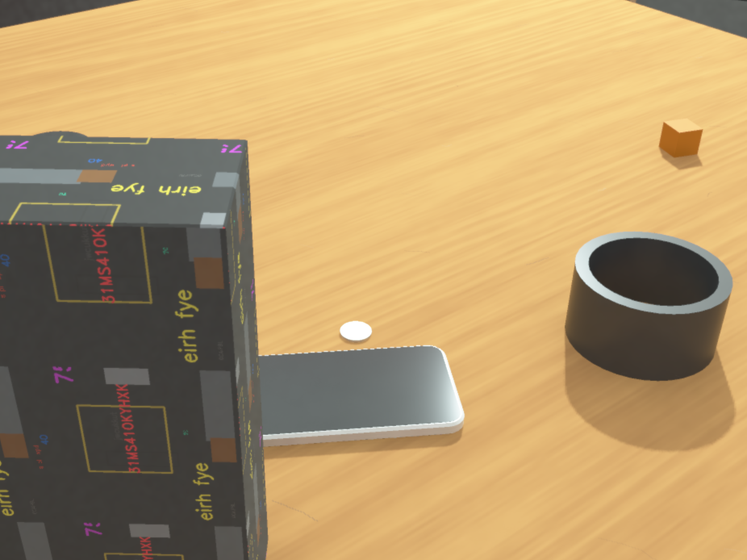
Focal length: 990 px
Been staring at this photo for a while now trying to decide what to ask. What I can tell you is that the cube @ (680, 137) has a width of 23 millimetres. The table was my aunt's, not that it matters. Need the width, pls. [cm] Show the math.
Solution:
Real size = 2.3 cm (from the question)
No estimate is needed, so the answer is 2.3 cm.
